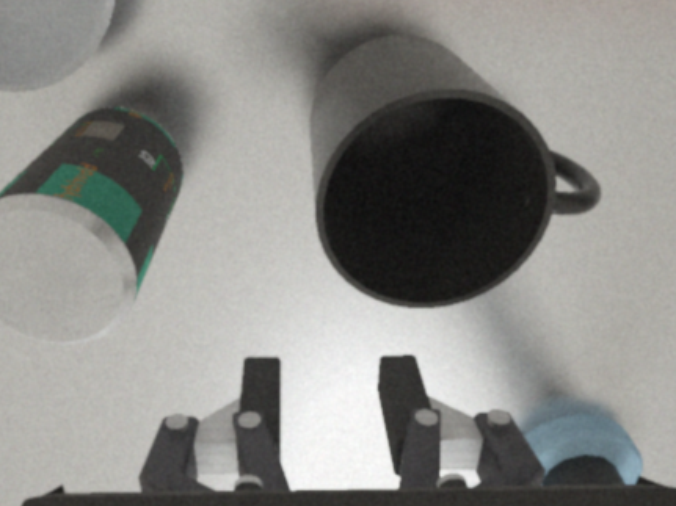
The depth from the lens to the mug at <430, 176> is 33.5 cm.
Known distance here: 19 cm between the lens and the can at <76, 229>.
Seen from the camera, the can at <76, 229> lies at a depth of 19 cm.
